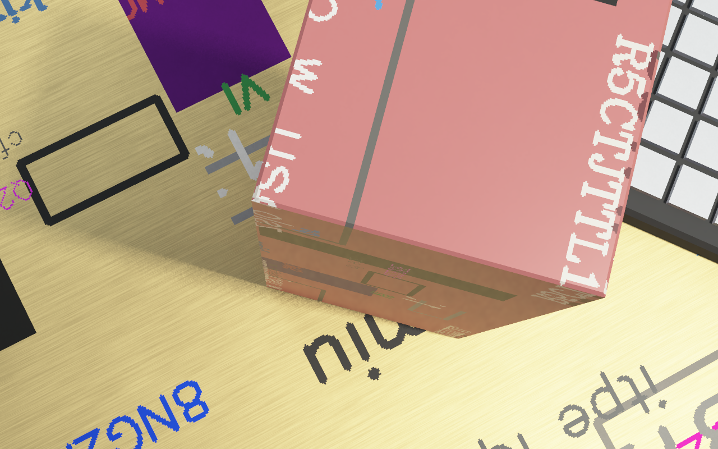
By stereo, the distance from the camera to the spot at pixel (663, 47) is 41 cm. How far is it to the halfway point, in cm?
20.5 cm.
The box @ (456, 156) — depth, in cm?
21.9 cm.
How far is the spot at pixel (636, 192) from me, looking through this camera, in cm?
40 cm.
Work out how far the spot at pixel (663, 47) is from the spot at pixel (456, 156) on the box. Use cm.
22.2 cm.
